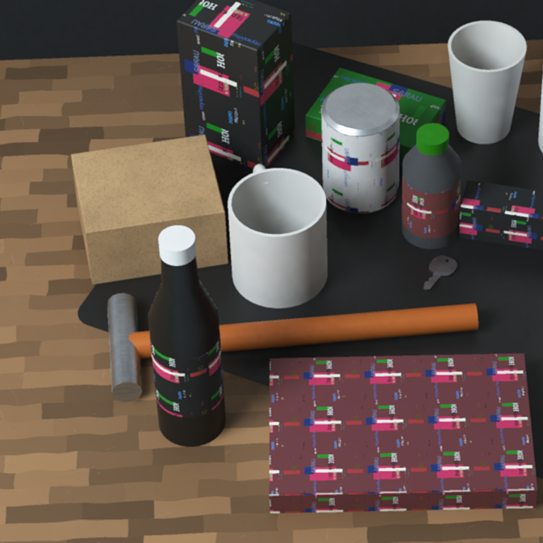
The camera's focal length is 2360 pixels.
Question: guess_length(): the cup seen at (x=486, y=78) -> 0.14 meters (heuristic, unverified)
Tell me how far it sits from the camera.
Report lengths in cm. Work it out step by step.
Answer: Physical size ≈ 12.0 cm
Edges: (484, 20), (497, 140)
Size in the image = √((497 − 484)² + (140 − 20)²) = 121 px
Distance from the camera = focal length × physical size / size in the image = 2360 × 12.0 / 121 = 234.0 cm
